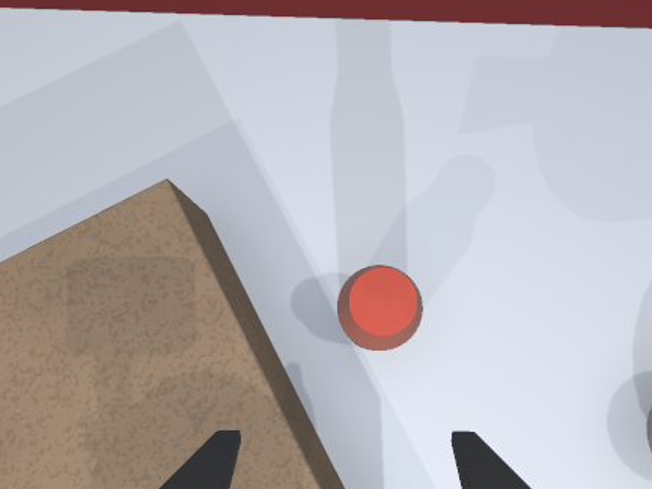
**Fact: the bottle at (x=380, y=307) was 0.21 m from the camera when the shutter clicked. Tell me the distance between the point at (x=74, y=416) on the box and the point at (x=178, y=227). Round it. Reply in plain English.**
0.1 m

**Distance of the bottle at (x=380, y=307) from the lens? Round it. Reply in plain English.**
Depth: 0.21 m.

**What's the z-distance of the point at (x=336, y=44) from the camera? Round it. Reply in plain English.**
0.35 m.

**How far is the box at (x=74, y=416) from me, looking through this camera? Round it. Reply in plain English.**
The camera is 0.24 m from the box at (x=74, y=416).

